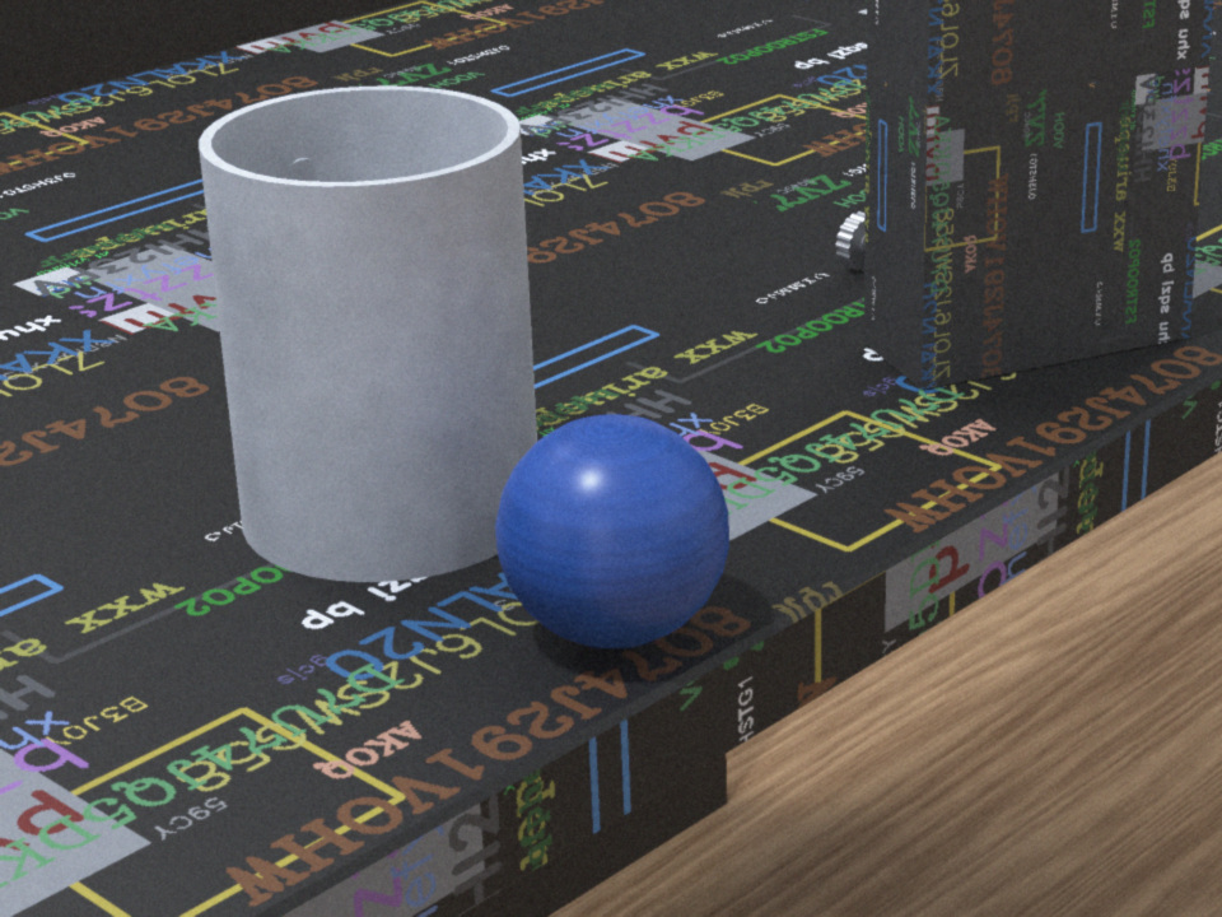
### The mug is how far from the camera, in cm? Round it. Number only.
60

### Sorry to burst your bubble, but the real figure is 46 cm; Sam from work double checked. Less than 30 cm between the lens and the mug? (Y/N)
N.

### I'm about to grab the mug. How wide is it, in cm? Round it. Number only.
6

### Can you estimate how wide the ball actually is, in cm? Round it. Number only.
4

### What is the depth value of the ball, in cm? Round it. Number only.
43

